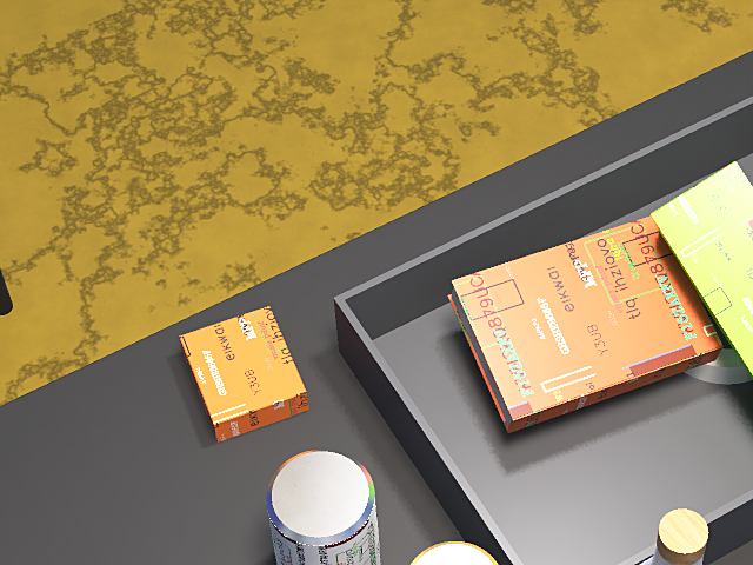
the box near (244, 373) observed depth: 4.7 feet.
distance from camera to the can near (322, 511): 4.2 feet.
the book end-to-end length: 0.6 feet.
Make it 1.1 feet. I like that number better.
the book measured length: 0.6 feet.
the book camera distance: 4.7 feet.
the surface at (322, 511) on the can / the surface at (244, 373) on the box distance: 0.6 feet.
